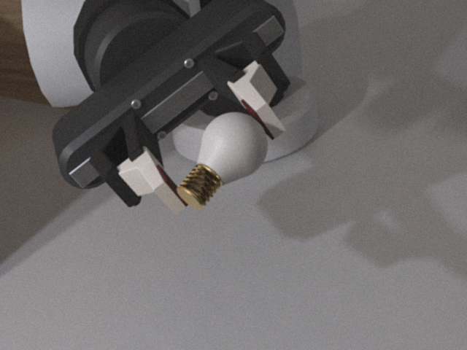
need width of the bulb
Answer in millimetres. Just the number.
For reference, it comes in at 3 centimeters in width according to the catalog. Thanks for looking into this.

30

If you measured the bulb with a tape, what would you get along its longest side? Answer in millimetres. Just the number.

54

